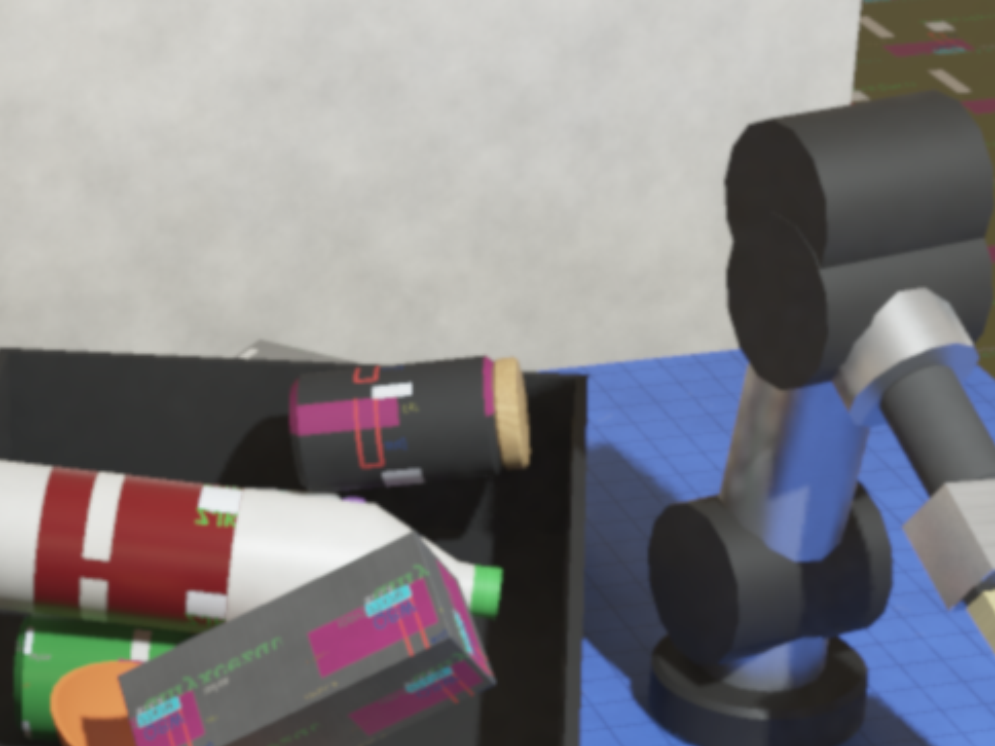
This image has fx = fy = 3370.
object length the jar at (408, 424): 0.15 m.
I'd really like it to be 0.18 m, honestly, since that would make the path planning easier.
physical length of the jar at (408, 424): 0.15 m.
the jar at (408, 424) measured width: 0.08 m.
